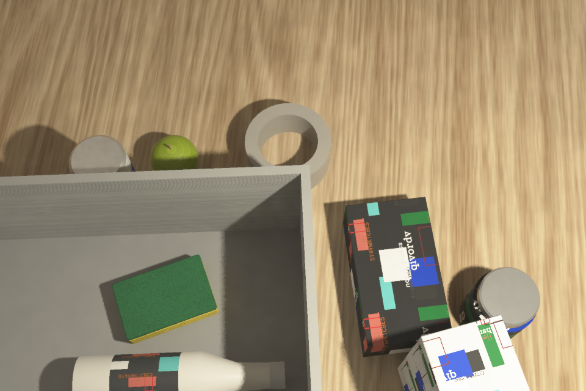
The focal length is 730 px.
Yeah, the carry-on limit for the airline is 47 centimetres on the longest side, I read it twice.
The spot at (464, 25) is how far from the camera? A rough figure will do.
~105 centimetres
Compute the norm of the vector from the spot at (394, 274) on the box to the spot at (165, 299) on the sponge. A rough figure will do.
~27 centimetres
